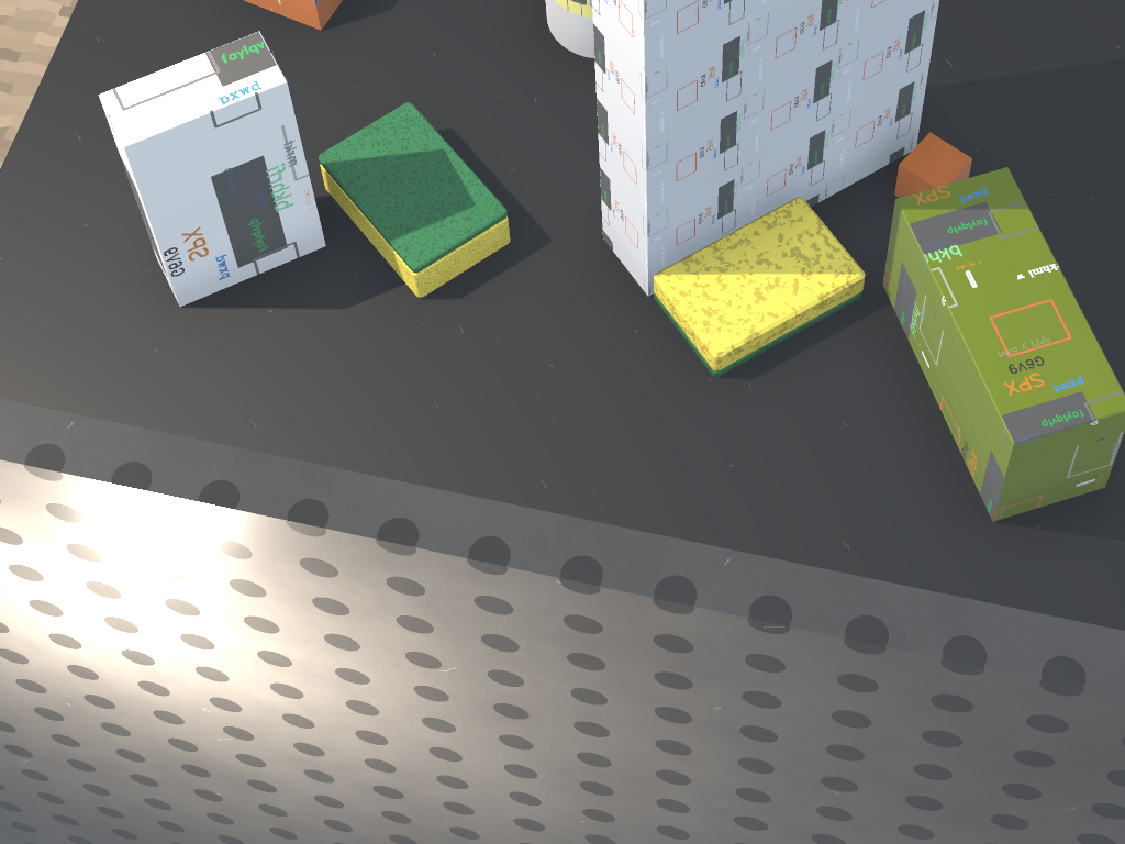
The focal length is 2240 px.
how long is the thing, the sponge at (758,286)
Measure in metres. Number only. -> 0.11
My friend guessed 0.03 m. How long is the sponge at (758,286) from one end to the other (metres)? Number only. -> 0.11
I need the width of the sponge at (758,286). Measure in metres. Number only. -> 0.07
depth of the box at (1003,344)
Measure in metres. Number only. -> 1.22
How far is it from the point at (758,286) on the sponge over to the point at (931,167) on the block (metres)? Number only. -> 0.13
